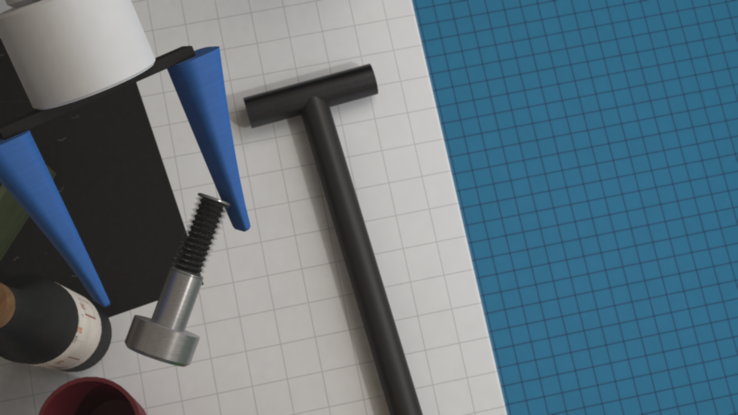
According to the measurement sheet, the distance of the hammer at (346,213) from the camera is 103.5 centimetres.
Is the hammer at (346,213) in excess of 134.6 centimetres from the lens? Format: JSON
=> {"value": false}
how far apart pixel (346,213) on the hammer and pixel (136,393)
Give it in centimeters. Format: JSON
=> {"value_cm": 27.2}
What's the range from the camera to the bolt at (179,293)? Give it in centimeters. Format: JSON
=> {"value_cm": 69.7}
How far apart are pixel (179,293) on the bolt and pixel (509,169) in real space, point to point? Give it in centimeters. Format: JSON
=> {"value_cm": 154.7}
